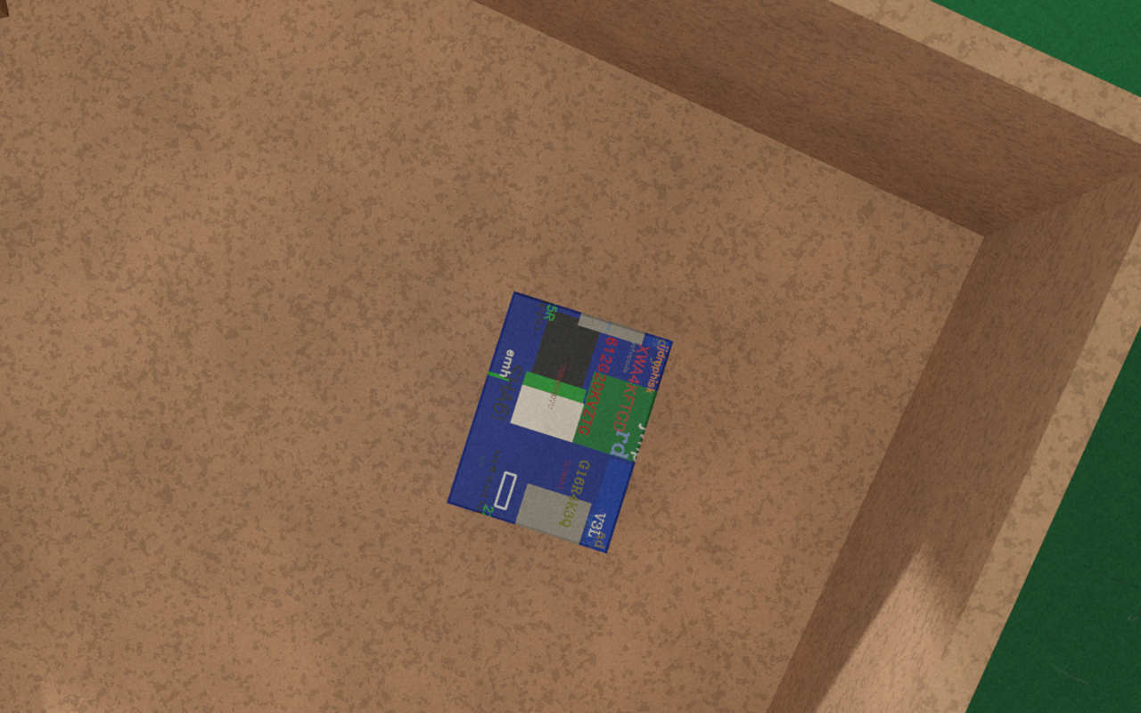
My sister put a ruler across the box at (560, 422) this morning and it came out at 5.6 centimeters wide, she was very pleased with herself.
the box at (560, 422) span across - 5.6 centimeters.
